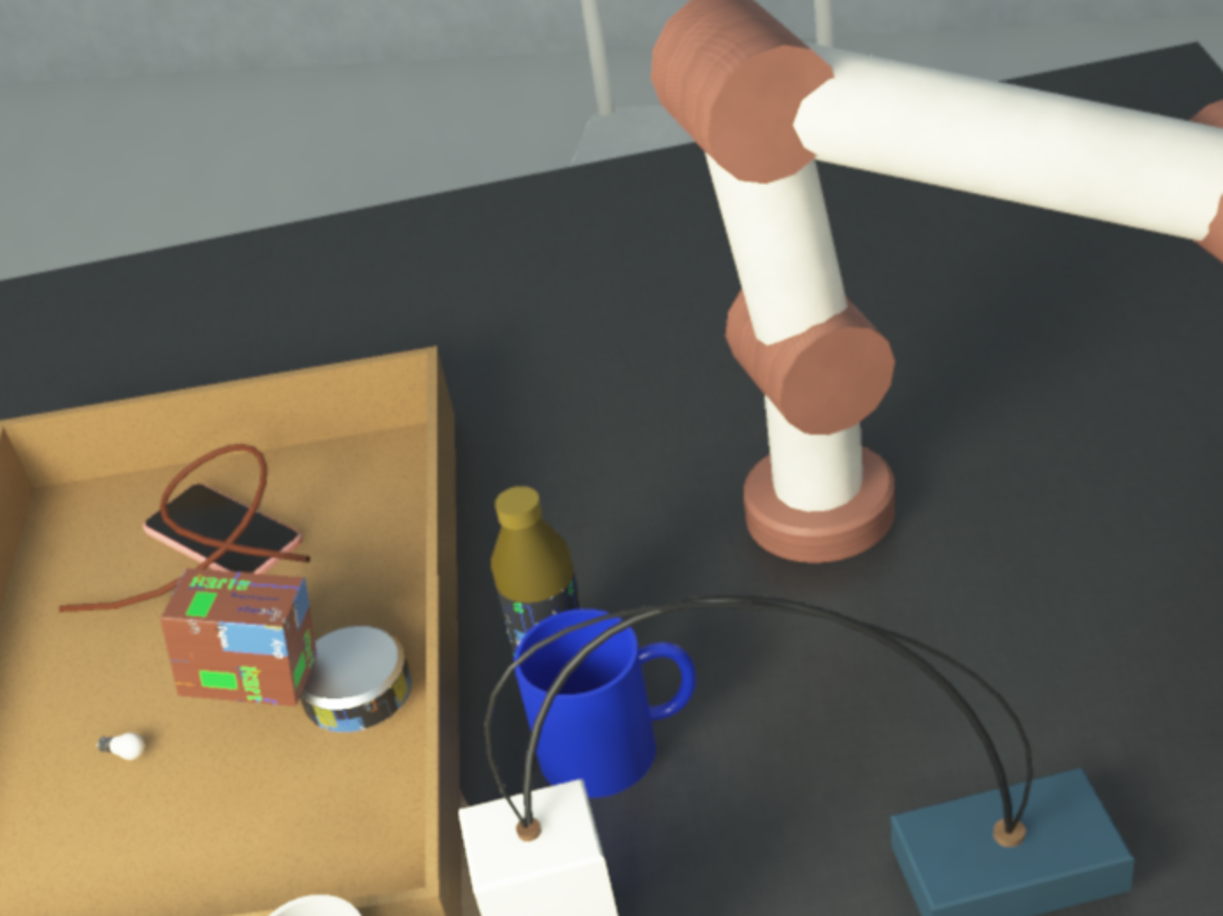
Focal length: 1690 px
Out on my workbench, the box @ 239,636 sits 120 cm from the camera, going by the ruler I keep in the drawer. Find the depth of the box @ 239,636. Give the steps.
Distance from the camera ≈ 120.0 cm (from the question)
No estimate is needed, so the answer is 120.0 cm.
